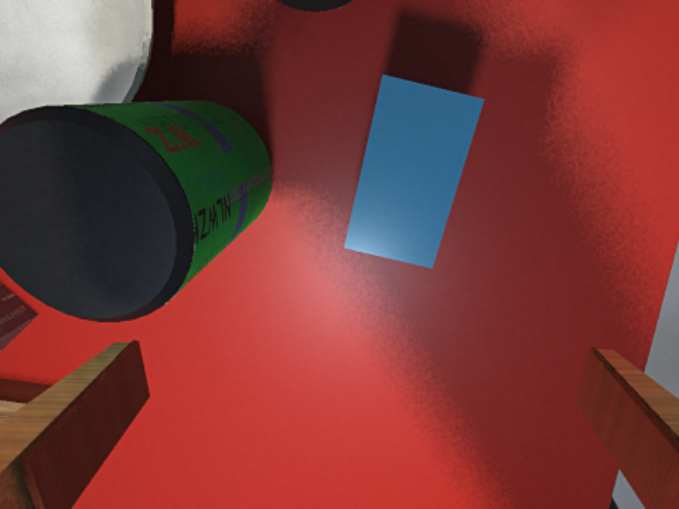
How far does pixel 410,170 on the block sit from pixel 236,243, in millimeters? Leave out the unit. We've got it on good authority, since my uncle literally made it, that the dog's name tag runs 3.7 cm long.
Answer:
123
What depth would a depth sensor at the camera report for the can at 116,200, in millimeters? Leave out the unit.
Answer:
139
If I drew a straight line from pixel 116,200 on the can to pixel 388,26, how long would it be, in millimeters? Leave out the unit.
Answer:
151
